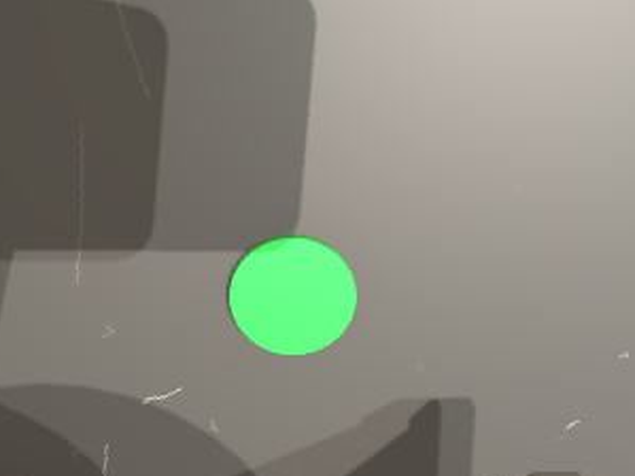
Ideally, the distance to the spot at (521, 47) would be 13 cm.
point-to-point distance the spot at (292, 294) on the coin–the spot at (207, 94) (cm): 3.6
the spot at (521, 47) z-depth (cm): 10.8
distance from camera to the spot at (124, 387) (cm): 12.5
